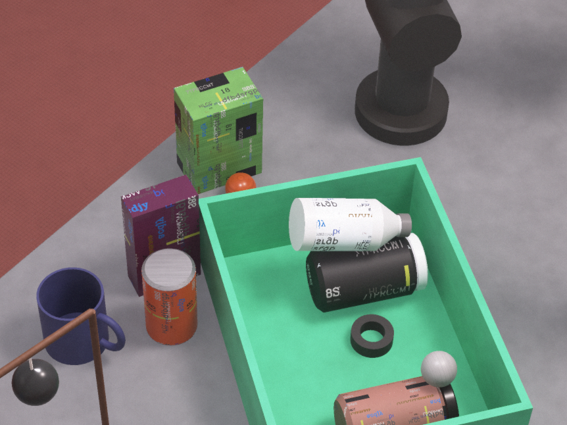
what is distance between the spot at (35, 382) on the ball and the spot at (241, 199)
roughly 0.61 m

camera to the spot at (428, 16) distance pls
roughly 1.94 m

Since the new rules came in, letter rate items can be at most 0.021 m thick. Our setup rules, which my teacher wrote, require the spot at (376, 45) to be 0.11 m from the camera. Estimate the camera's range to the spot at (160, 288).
roughly 1.79 m

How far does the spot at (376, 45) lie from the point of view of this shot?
roughly 2.25 m

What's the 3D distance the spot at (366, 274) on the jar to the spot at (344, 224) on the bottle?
roughly 0.08 m

